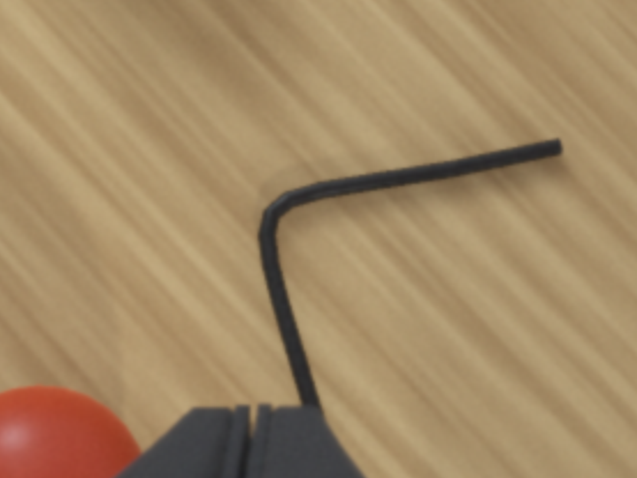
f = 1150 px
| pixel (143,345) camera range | 26 cm |
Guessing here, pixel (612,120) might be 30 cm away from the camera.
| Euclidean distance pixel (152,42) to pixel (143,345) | 7 cm |
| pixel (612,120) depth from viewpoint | 28 cm |
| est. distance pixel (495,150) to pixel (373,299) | 5 cm |
